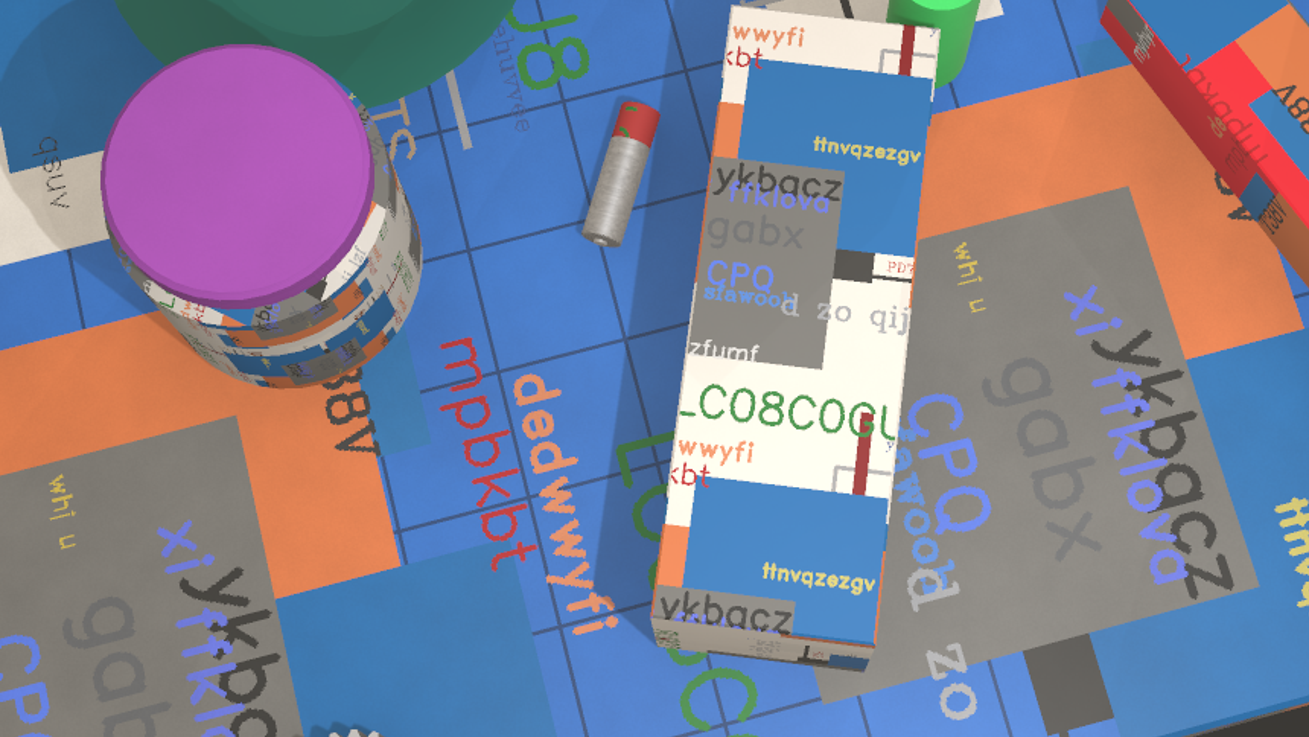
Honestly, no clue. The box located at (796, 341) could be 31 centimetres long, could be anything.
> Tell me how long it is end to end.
20.9 centimetres end to end.
